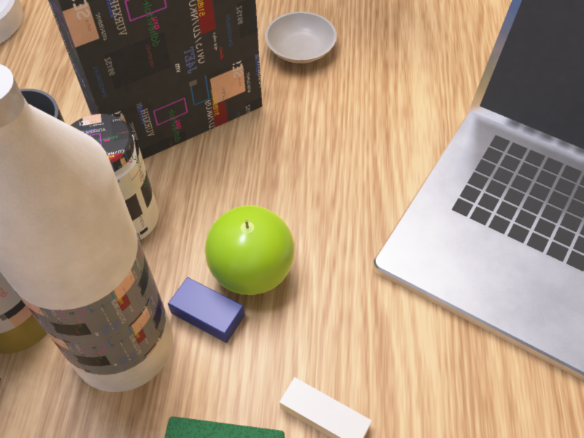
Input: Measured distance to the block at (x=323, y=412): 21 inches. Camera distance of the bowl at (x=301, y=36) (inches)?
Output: 31.5
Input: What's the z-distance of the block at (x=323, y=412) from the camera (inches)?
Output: 21
